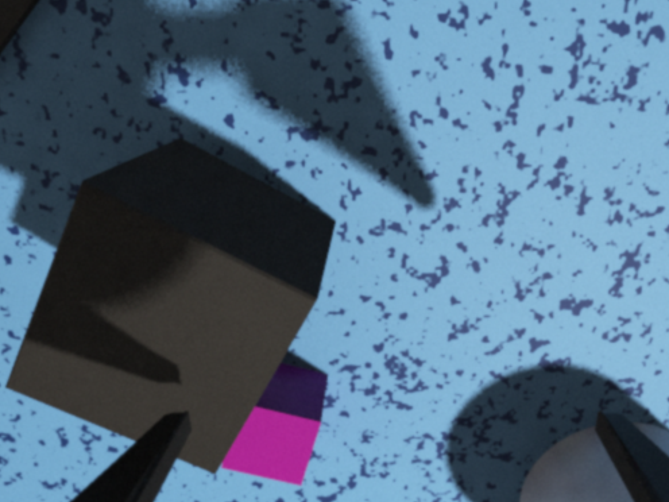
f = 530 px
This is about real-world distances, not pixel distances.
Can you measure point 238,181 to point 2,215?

9.4 cm

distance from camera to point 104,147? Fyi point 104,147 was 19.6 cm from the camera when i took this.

19.6 cm

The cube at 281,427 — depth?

19.5 cm

